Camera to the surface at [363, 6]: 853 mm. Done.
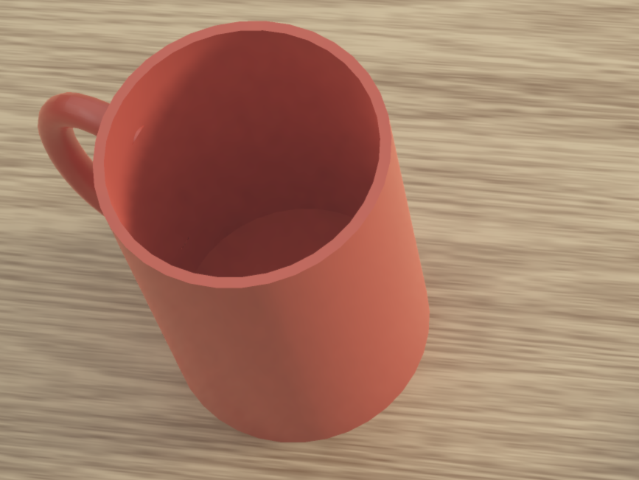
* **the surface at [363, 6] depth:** 853 mm.
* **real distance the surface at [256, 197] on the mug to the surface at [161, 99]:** 94 mm.
